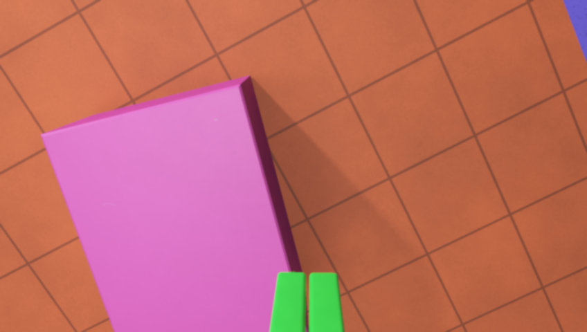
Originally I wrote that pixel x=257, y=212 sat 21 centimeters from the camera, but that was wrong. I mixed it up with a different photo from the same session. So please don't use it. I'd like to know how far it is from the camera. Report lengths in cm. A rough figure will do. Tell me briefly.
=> Around 19 centimeters.
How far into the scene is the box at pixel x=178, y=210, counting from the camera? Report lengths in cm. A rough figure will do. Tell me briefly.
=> 19 centimeters, roughly.
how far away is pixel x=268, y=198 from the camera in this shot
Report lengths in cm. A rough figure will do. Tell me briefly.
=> It's roughly 19 centimeters from the lens.
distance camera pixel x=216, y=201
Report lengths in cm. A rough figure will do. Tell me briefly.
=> Its depth is about 19 centimeters.
